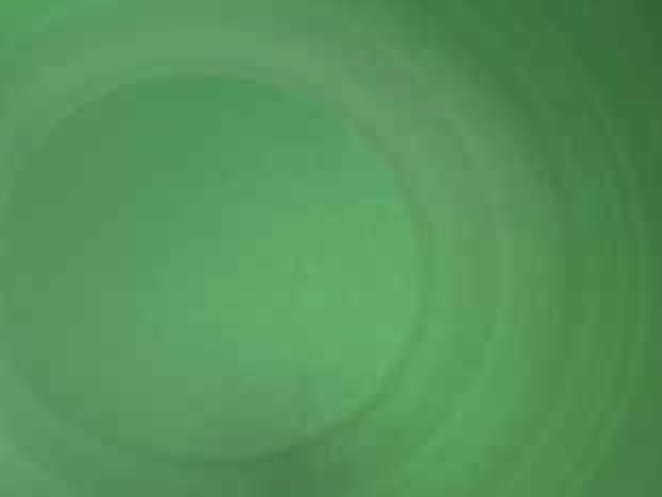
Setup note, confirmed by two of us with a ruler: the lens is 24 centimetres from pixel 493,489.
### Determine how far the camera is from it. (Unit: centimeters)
24 centimetres

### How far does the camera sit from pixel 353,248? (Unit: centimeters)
23.2 centimetres

